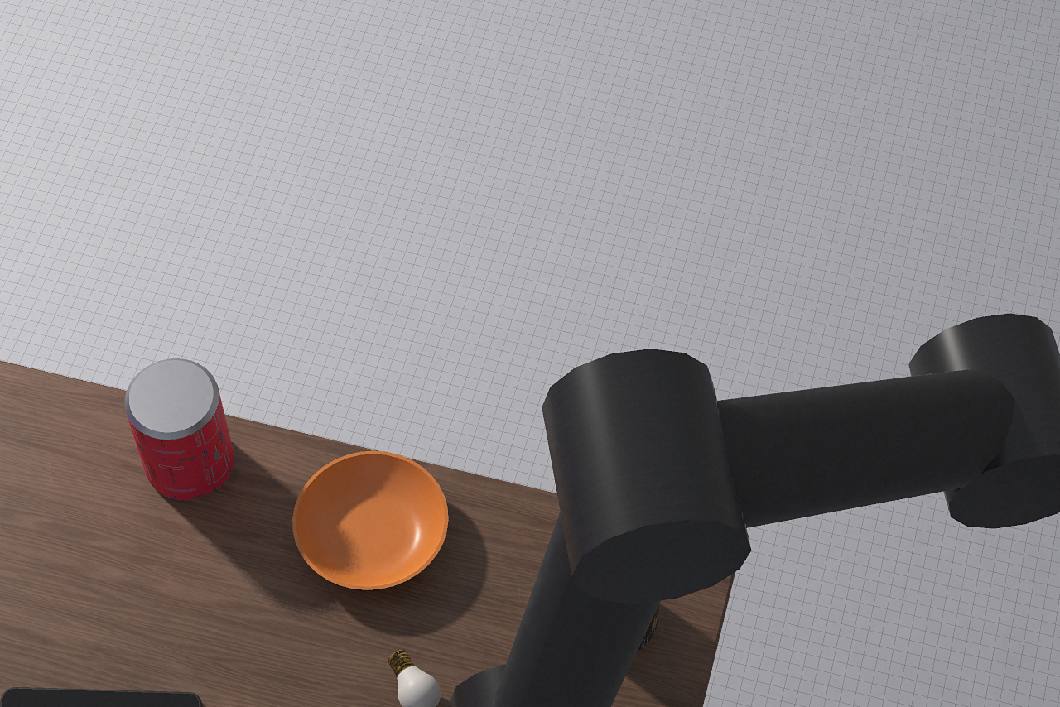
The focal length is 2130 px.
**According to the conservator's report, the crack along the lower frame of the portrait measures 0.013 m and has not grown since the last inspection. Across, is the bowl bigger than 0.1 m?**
yes

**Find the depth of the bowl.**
I'd say 1.73 m.

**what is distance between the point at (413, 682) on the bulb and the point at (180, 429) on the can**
Straight line: 0.27 m.

